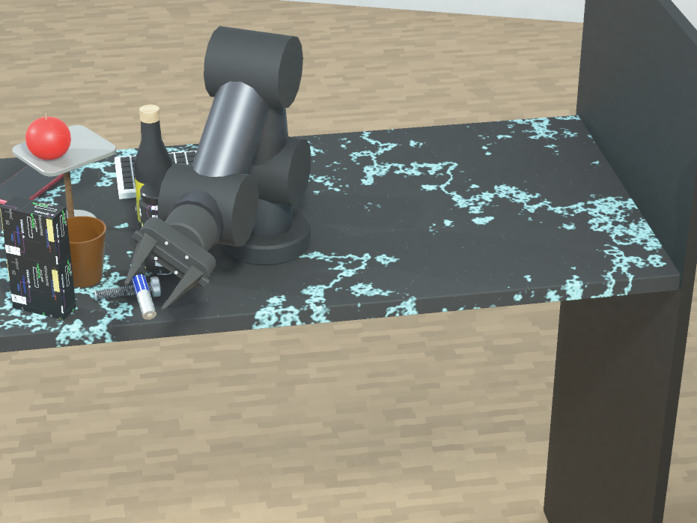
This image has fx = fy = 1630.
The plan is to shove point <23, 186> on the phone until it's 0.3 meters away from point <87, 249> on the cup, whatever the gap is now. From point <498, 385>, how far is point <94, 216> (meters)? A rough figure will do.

approx. 1.5 meters

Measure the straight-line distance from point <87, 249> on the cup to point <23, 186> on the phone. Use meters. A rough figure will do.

approx. 0.4 meters

